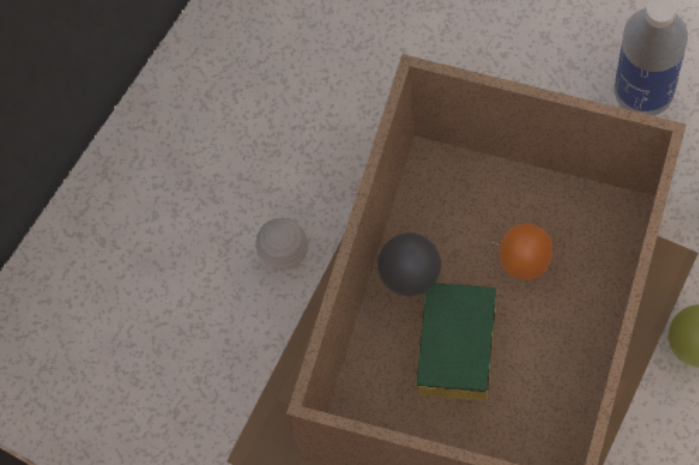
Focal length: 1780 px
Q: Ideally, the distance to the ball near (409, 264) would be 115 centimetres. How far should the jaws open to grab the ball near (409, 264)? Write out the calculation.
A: Depth ≈ 184.2 cm
Opposite edges: (378, 264), (440, 264)
Size in pixels = 440 - 378 = 62 px
Real size = depth × size in pixels / focal length = 184.2 × 62 / 1780 = 6.4 cm
